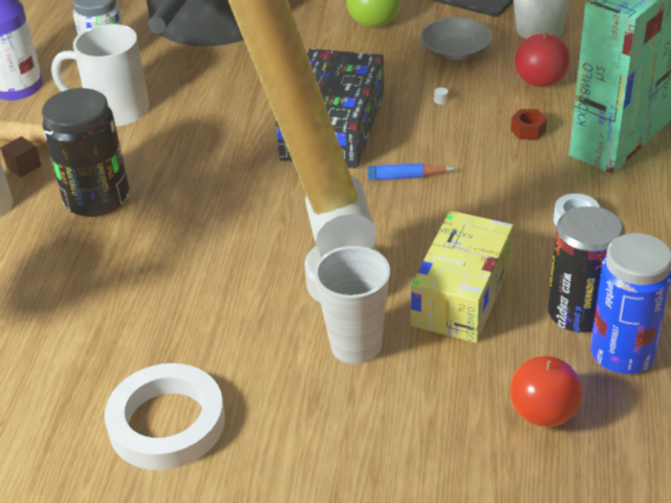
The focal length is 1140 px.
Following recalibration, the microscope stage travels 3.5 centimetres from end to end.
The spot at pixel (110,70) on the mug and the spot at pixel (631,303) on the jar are 72.6 centimetres apart.
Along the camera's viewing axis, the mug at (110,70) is 143.6 centimetres out.
